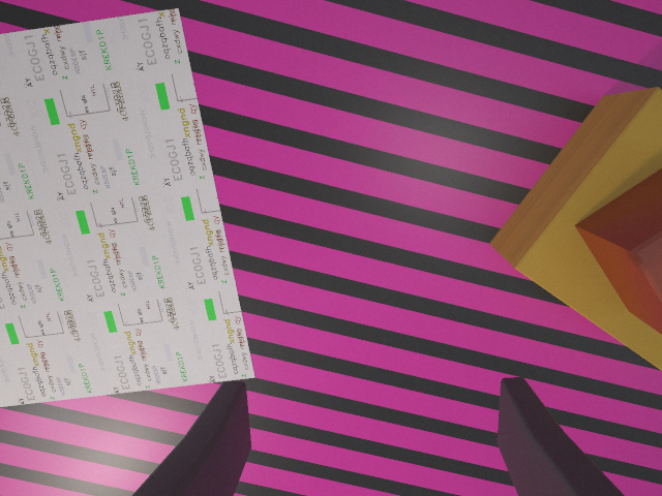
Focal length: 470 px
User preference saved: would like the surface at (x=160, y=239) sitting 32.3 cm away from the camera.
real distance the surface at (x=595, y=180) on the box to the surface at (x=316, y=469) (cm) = 24
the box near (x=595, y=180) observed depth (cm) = 20
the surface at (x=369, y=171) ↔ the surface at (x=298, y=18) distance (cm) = 8.6
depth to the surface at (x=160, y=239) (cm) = 28
